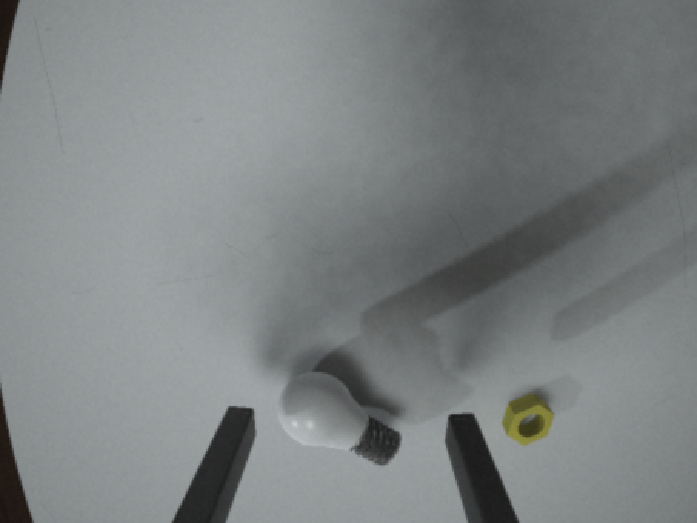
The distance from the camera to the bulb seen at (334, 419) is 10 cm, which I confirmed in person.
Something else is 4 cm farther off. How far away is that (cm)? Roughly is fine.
Going by the figure you gave, it's 14 cm.
